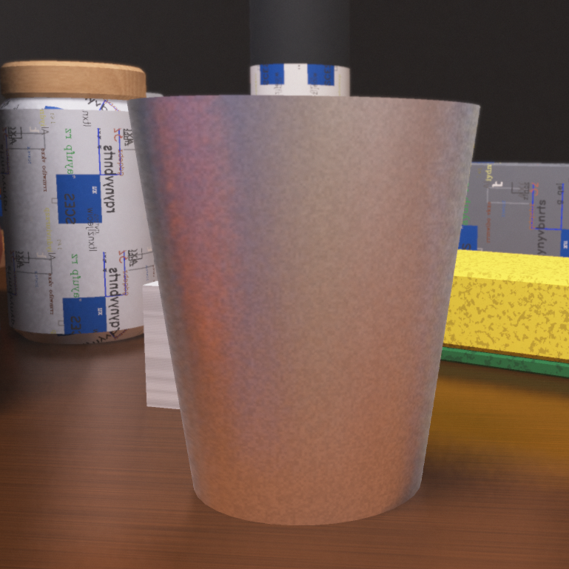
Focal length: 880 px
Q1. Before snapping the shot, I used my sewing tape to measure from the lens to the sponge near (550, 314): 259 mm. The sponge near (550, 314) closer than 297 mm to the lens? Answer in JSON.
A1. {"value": true}

